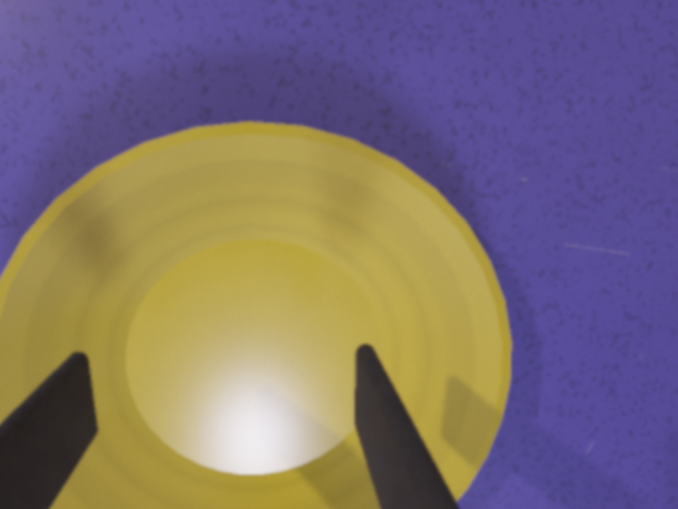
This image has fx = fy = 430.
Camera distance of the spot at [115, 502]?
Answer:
around 13.3 cm
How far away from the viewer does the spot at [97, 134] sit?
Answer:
around 12.1 cm
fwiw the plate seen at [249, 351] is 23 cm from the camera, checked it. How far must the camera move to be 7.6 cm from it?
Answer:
15.4 cm
